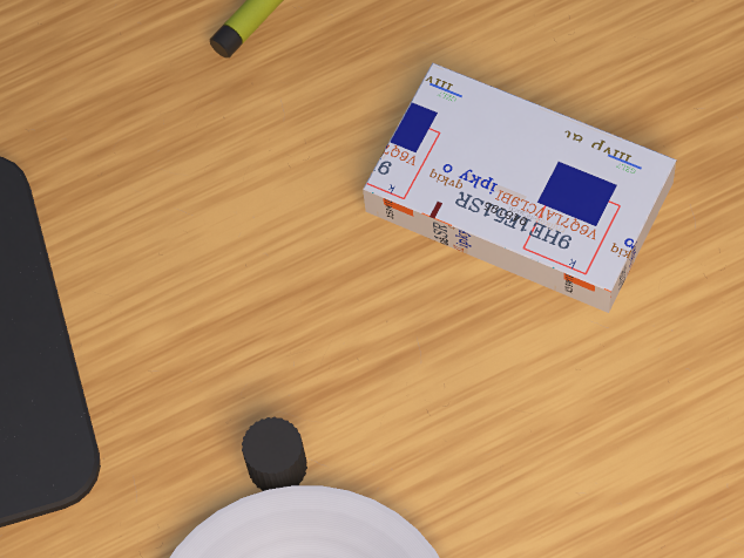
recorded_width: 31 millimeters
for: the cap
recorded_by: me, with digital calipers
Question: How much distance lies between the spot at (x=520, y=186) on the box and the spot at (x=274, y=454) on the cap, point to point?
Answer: 203 millimeters

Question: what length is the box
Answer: 150 millimeters

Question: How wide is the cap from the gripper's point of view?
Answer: 31 millimeters

